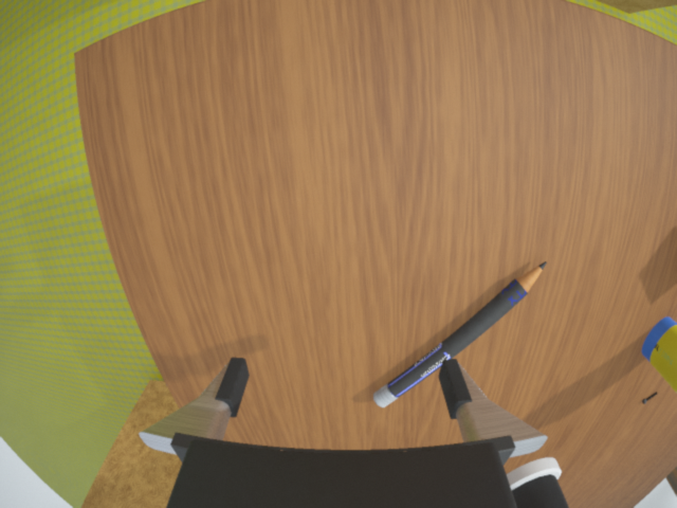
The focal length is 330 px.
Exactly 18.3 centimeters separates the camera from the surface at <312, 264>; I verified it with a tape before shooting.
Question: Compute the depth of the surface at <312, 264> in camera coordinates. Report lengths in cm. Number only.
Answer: 18.3

